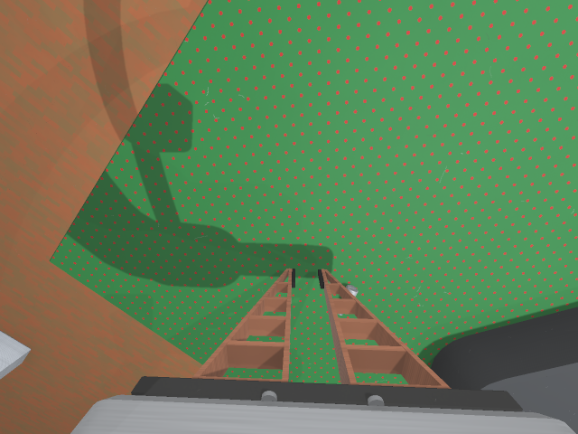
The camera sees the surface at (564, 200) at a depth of 14 cm.
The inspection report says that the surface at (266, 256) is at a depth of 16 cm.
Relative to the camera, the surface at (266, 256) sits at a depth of 16 cm.
